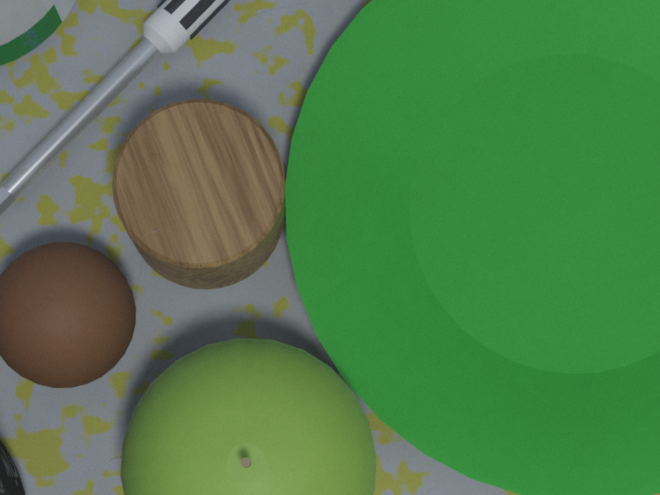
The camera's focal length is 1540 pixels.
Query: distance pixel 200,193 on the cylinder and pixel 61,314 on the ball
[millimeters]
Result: 51
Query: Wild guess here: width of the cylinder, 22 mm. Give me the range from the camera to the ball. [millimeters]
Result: 429
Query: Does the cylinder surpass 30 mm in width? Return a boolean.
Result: True
